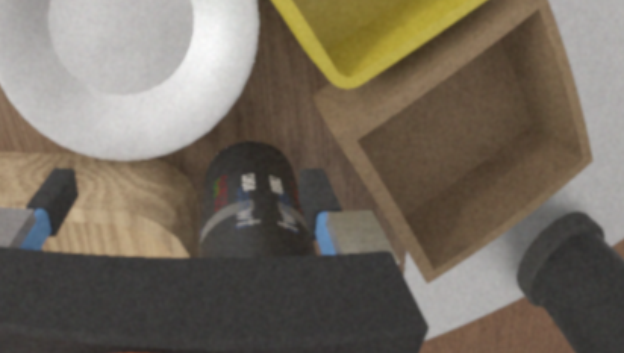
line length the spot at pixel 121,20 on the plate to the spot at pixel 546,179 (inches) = 10.2
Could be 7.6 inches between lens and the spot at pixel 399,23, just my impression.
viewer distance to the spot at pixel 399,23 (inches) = 8.1
